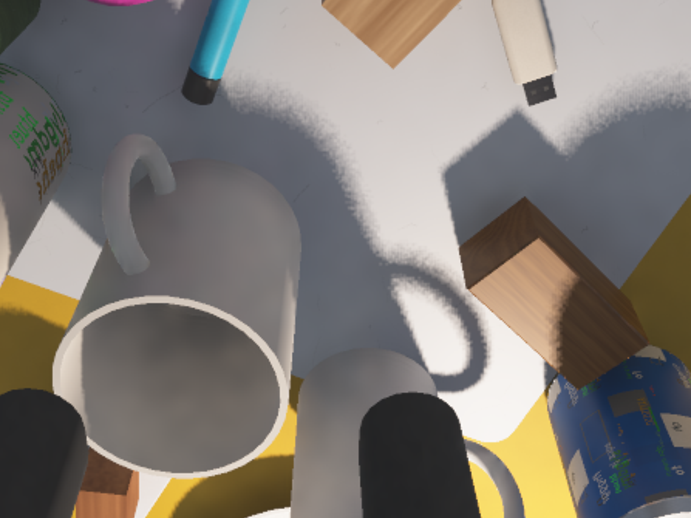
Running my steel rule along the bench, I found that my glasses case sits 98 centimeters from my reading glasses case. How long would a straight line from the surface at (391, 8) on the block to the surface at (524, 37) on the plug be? 6.8 centimeters
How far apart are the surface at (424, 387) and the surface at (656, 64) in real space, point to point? 18.8 centimeters
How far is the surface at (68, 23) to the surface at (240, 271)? 13.4 centimeters
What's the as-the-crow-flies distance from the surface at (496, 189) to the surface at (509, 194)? 0.6 centimeters
